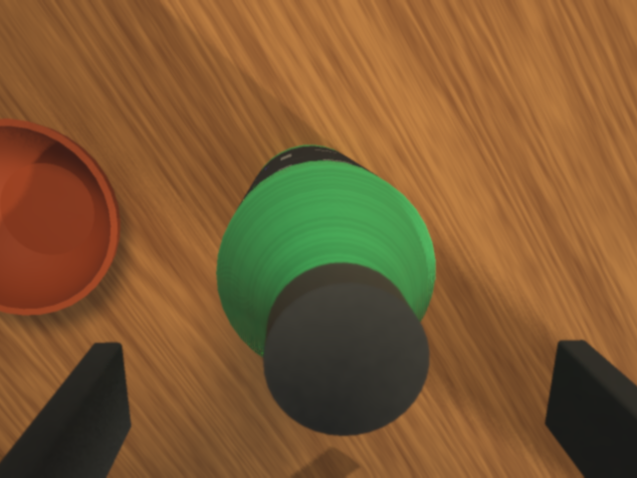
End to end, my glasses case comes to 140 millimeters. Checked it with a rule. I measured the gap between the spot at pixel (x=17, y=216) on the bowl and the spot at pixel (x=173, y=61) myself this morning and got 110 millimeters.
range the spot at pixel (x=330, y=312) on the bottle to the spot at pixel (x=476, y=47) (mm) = 201
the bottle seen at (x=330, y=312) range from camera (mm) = 89
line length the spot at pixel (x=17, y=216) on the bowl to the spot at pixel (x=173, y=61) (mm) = 110
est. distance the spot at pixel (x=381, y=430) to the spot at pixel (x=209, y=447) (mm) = 99
